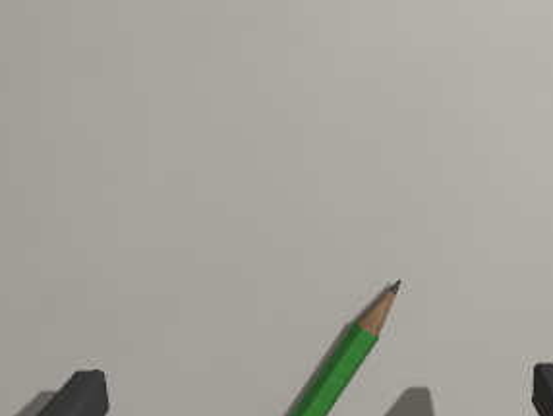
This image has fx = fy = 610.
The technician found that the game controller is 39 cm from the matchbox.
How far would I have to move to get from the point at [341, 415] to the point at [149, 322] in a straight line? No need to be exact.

around 7 cm

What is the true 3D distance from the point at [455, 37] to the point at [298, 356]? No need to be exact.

around 11 cm

